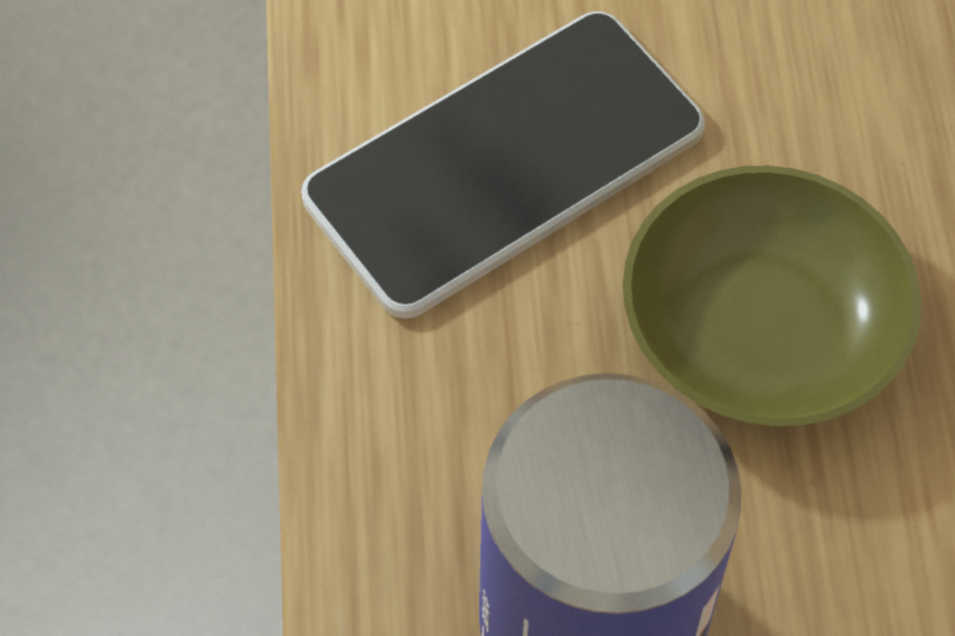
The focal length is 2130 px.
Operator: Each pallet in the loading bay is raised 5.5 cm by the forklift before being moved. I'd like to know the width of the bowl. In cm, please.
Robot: 10.2 cm.
